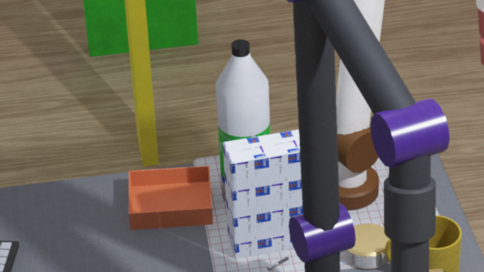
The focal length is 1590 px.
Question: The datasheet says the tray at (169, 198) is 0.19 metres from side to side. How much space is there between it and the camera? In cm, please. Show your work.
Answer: Actual size = 19.0 cm (given)
Edges: (129, 200), (210, 195)
Size in the image = √((210 − 129)² + (200 − 195)²) = 81 px
Distance = focal length × actual size / size in the image = 1590 × 19.0 / 81 = 373.0 cm
